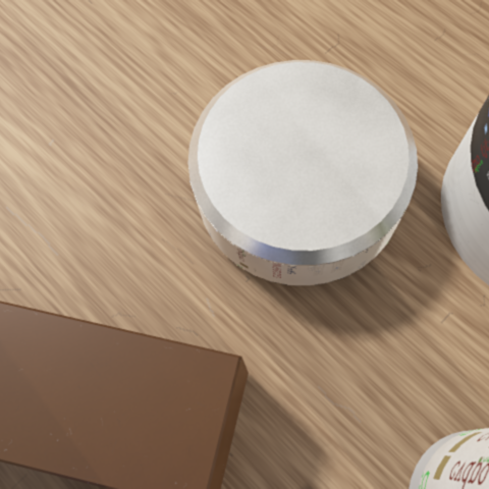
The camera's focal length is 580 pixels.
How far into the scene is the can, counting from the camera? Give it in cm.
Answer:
21 cm
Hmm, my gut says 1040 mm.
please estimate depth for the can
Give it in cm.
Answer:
21 cm
